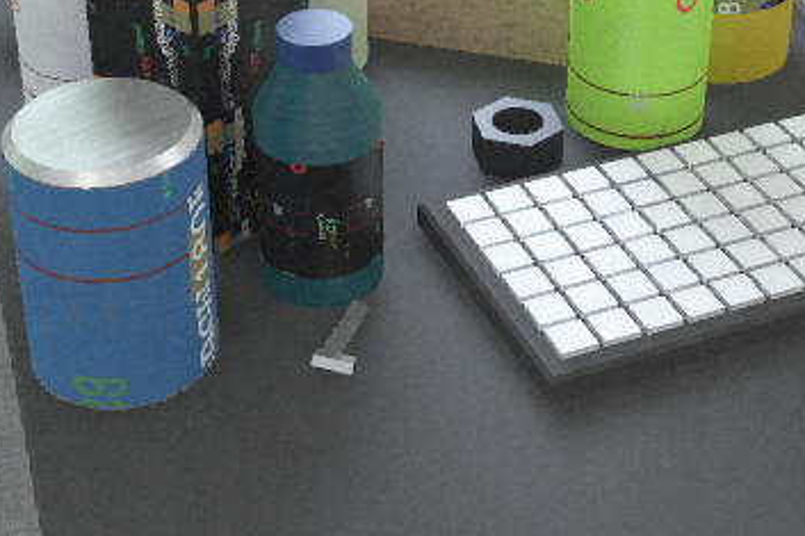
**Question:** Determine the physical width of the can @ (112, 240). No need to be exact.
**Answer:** Something like 7 centimeters.

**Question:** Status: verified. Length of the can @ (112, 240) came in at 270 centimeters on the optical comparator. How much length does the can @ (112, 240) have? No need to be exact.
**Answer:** I think there's been a mix-up: it looks like 13 centimeters, not 270 centimeters.

